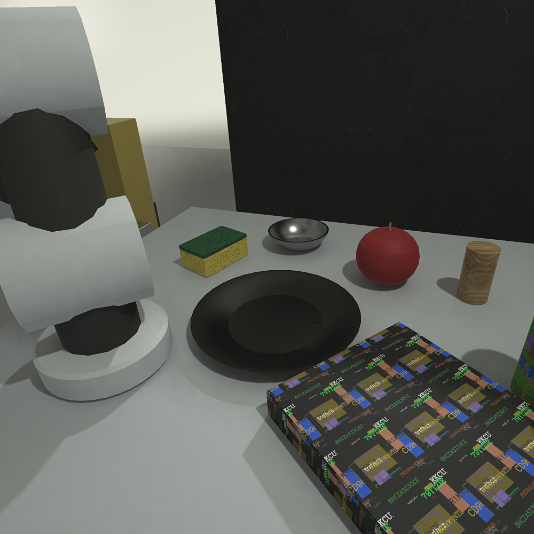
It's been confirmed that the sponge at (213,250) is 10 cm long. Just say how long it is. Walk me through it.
Actual span = 10.0 cm, as given
Answer: 10.0 cm
